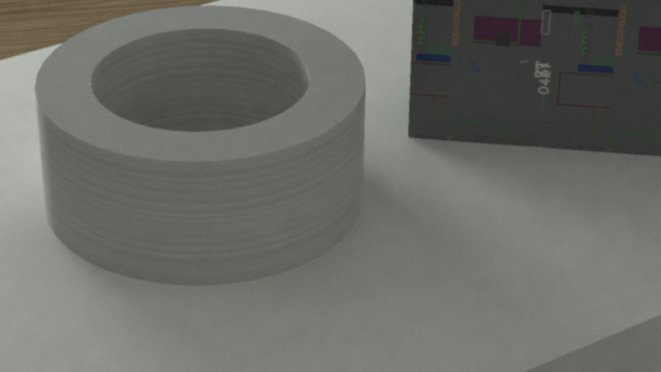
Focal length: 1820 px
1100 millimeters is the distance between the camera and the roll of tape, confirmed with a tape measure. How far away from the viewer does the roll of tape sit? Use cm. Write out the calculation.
Distance ≈ 110.0 cm (your figure)
No estimate is needed, so the answer is 110.0 cm.
